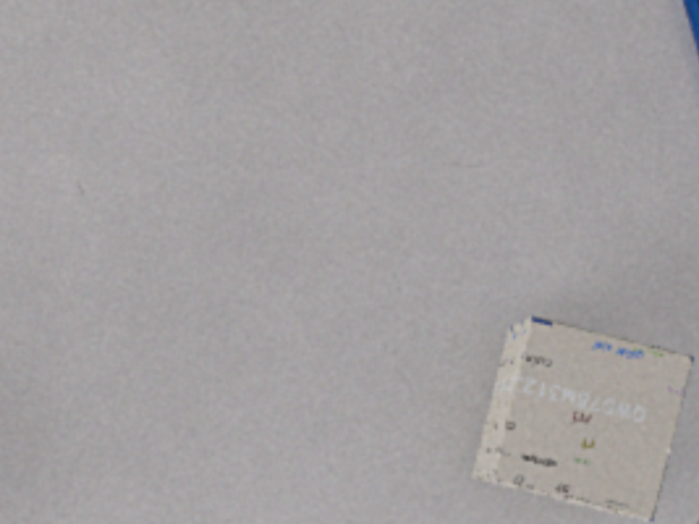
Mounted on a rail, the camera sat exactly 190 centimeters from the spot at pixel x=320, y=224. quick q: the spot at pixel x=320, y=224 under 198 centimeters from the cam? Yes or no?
yes
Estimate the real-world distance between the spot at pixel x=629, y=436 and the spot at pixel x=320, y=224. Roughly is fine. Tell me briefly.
The distance from the spot at pixel x=629, y=436 to the spot at pixel x=320, y=224 is 23 centimeters.
